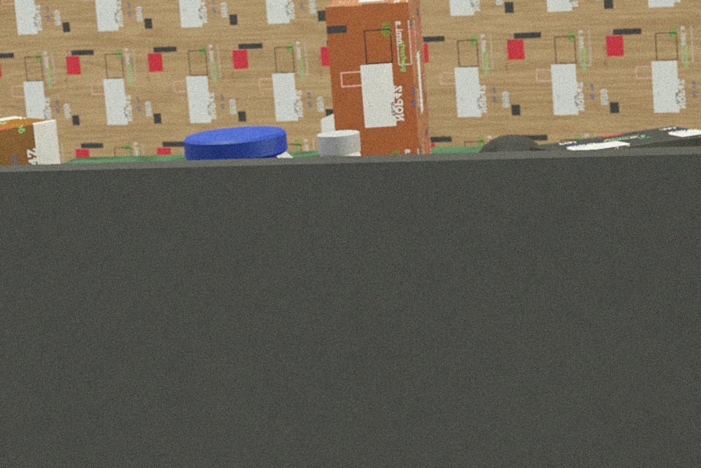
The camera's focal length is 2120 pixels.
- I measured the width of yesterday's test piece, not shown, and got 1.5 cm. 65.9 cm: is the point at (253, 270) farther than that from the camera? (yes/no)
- yes
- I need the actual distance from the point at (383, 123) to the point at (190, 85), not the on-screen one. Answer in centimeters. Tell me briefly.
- roughly 346.8 cm
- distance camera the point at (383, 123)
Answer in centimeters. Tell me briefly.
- 161.6 cm, roughly.
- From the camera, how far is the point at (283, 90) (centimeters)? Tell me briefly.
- Approximately 495.3 cm.
